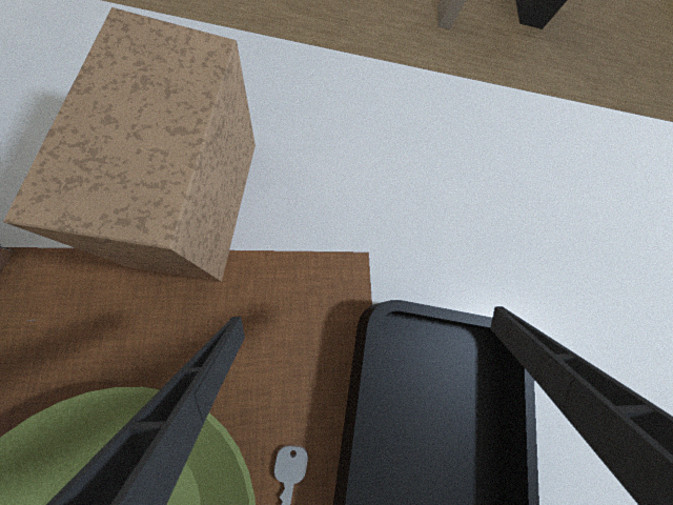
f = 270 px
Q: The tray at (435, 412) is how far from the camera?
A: Roughly 0.187 m.
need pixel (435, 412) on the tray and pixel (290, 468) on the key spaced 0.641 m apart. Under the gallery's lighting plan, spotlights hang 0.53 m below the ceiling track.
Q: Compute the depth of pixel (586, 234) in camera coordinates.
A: Roughly 0.254 m.
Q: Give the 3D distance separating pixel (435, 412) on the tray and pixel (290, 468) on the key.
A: Roughly 0.101 m.
